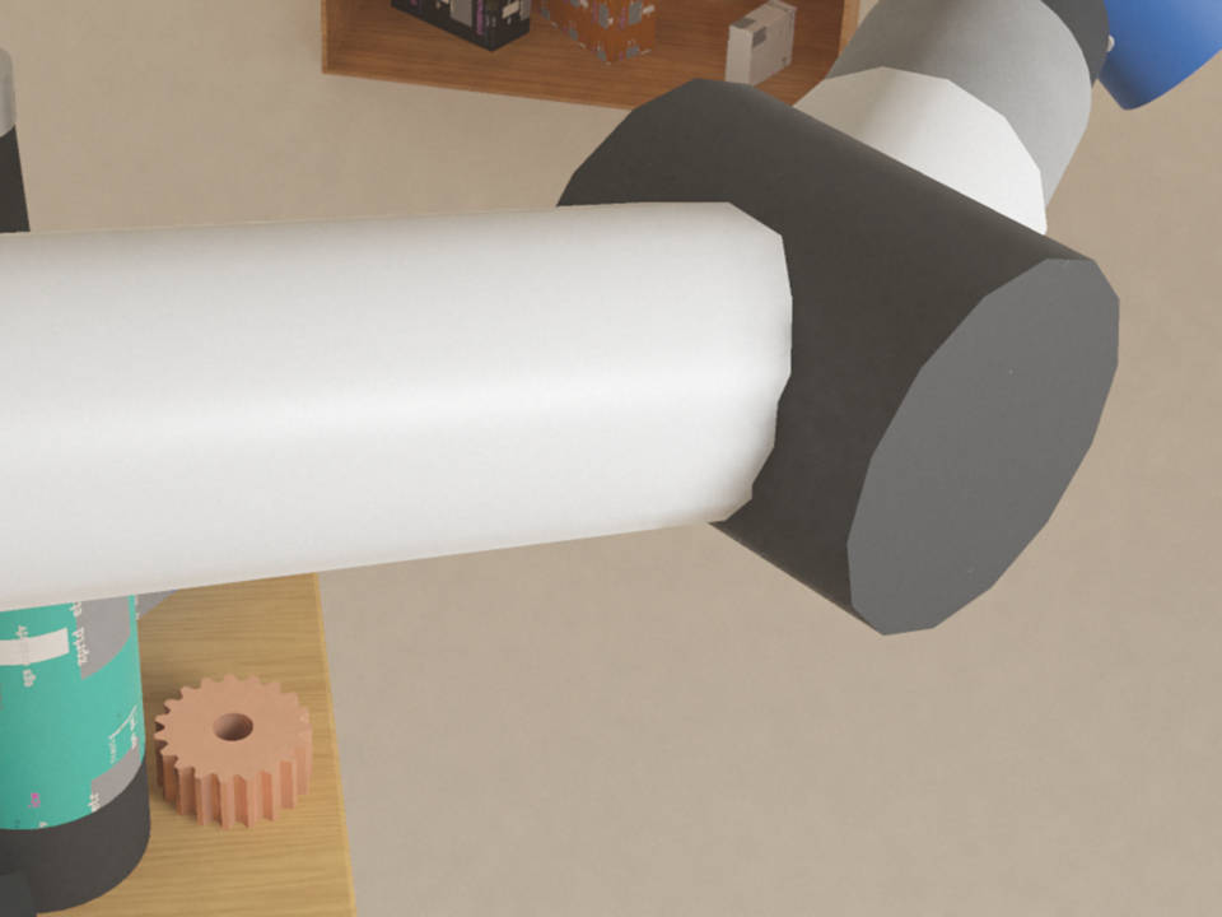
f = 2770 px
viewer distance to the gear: 38 inches
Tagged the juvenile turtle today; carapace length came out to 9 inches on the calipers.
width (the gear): 2 inches
